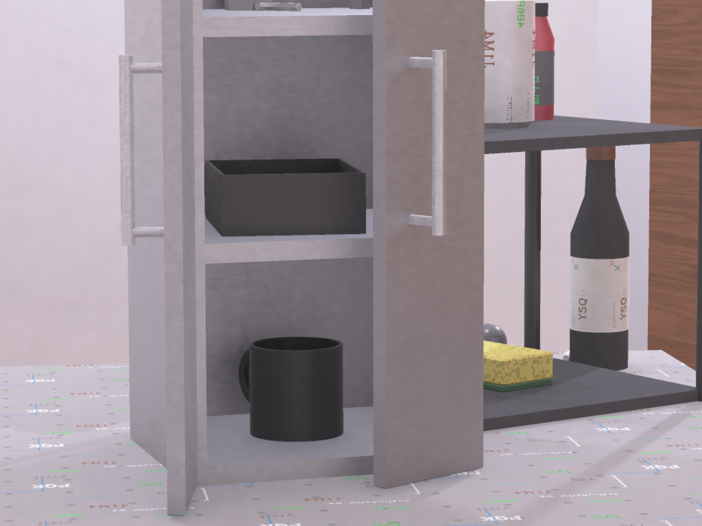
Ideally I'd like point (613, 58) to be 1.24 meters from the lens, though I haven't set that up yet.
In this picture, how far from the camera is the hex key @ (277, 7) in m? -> 2.19 meters
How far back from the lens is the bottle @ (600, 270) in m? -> 2.6 meters
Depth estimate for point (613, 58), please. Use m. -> 4.56 meters
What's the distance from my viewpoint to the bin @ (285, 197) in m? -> 2.1 meters
